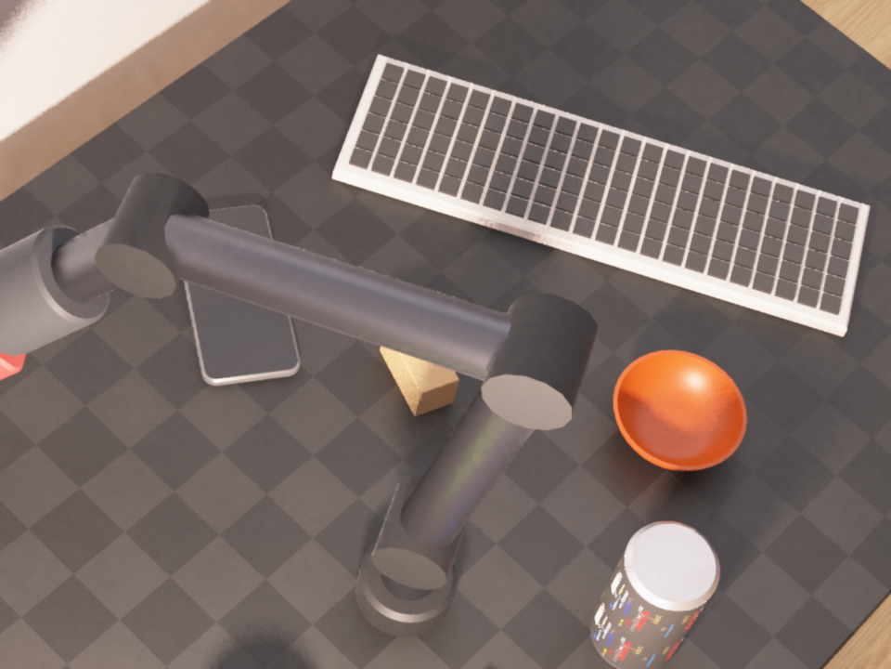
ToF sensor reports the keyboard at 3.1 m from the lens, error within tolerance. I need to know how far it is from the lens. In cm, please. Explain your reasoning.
Distance from the camera ≈ 310.0 cm (as stated)
Answer: 310.0 cm
